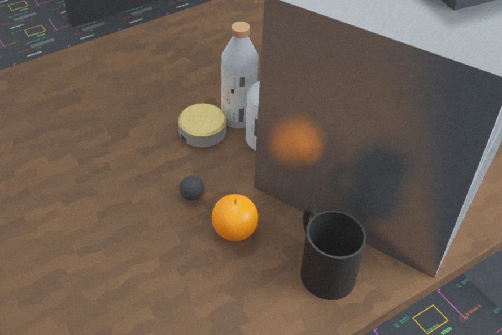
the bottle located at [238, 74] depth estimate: 1.06 meters
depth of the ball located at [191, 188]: 0.99 meters
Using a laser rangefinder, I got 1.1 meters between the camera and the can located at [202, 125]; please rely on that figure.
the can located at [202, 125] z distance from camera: 1.1 meters
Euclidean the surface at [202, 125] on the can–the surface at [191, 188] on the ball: 0.14 meters
